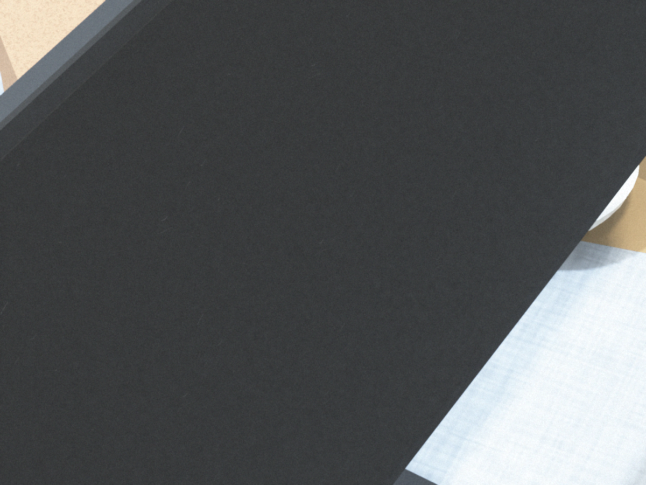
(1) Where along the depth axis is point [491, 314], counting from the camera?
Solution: 86.2cm
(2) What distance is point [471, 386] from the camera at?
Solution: 100.5cm
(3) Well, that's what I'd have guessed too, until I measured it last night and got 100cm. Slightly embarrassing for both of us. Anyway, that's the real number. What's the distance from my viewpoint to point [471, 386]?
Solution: 100cm
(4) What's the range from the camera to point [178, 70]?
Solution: 55.4cm
